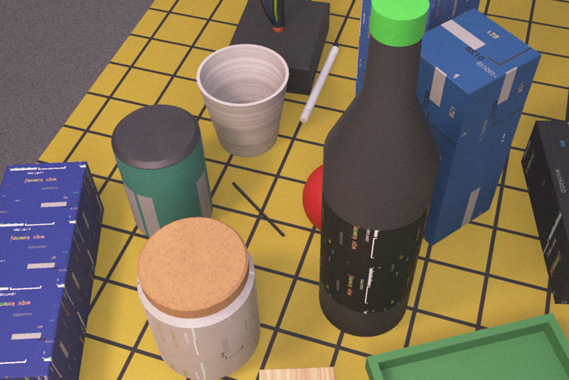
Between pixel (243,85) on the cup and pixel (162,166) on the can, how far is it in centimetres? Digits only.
18.9

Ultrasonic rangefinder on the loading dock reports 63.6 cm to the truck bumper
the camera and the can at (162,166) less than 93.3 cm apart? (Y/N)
Y

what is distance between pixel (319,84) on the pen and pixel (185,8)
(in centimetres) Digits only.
22.2

